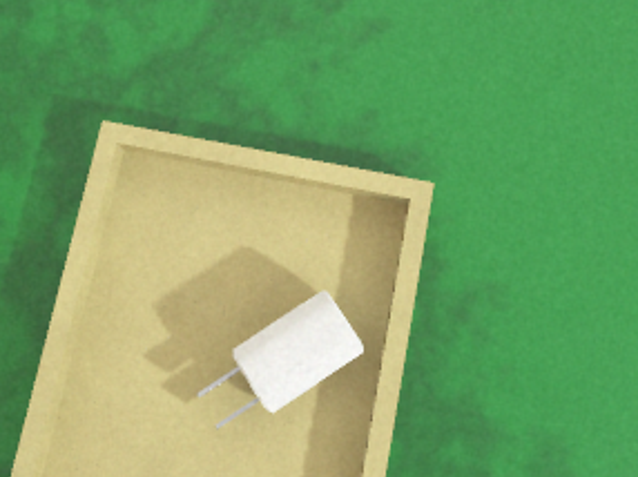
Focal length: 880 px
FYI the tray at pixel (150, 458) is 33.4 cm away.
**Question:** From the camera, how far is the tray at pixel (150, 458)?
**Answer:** The depth is 33.4 cm.

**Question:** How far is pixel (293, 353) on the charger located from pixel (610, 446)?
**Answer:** I get 12.1 cm.

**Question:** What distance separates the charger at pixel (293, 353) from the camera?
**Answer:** The camera is 31.5 cm from the charger at pixel (293, 353).

